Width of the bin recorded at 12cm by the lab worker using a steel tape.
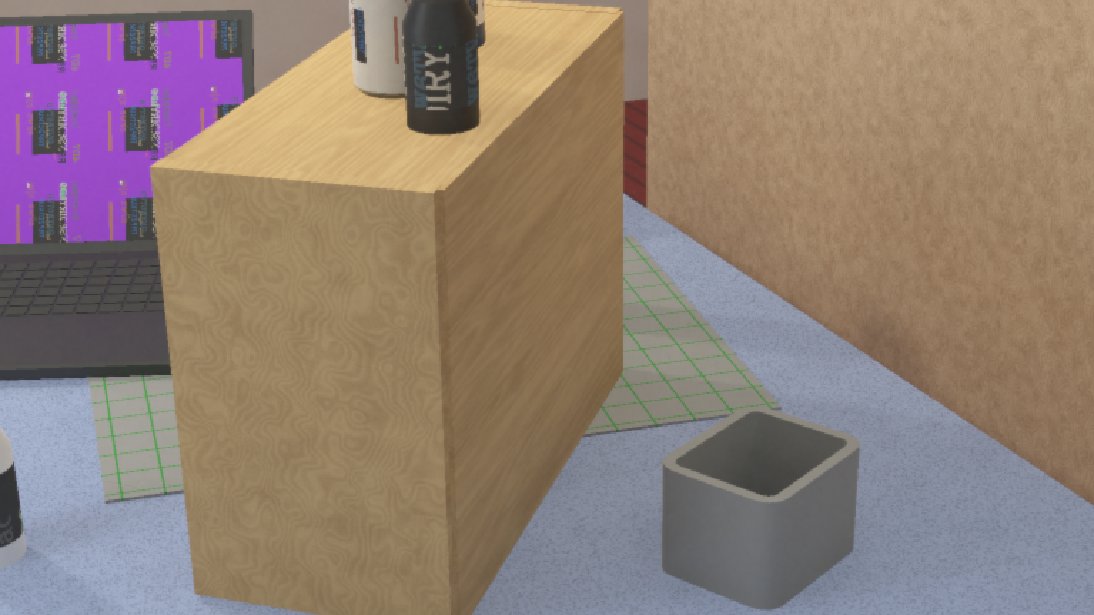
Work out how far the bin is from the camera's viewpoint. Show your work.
Actual size = 12.0 cm, as given
Endpoints: (662, 502), (854, 514)
Size in pixels = √((854 - 662)² + (514 - 502)²) = 192 px
Focal length ≈ 1940 px
Distance from the camera = focal length × actual size / size in pixels = 1940 × 12.0 / 192 = 121.2 cm
